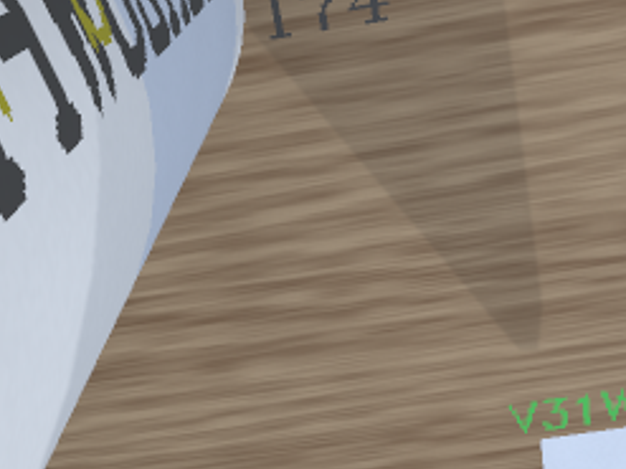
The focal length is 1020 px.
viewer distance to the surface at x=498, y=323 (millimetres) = 170
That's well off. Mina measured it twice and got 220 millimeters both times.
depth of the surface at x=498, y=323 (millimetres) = 220
